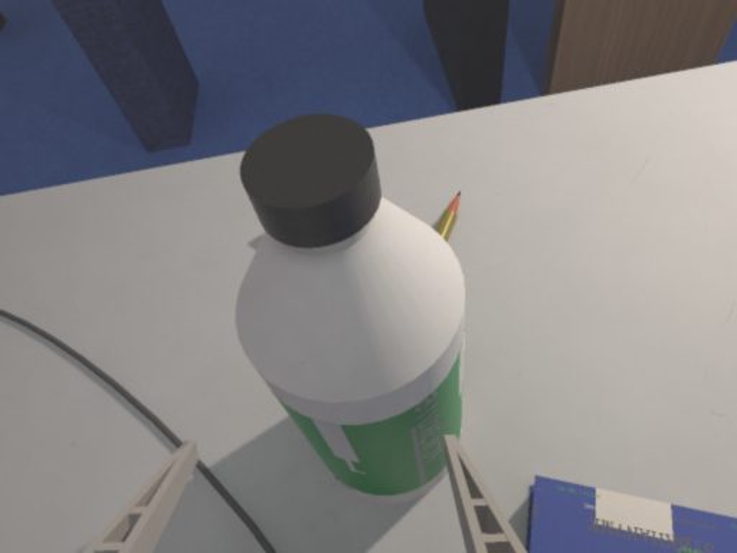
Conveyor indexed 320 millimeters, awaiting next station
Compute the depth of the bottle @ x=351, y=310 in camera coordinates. About 124 millimeters
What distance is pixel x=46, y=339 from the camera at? About 310 millimeters
